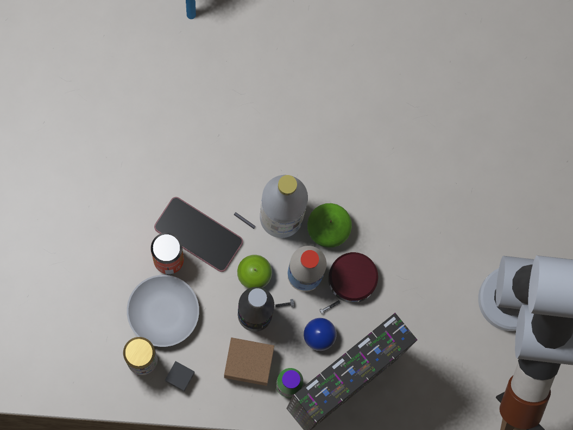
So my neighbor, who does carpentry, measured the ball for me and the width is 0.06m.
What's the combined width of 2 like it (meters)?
0.12m
